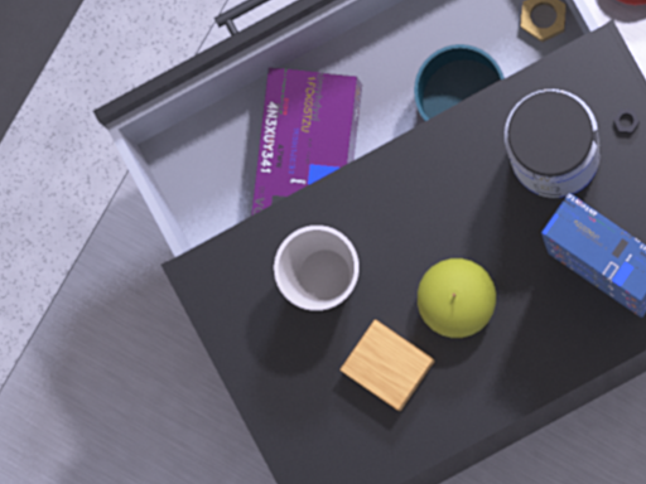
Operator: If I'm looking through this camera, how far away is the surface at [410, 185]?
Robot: The camera is 313 cm from the surface at [410, 185].
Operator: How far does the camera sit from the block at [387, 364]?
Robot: That's 309 cm.
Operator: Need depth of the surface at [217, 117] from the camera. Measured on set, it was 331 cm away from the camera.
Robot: Based on your figure, 331 cm.
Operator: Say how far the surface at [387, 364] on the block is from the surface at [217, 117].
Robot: Straight line: 34 cm.
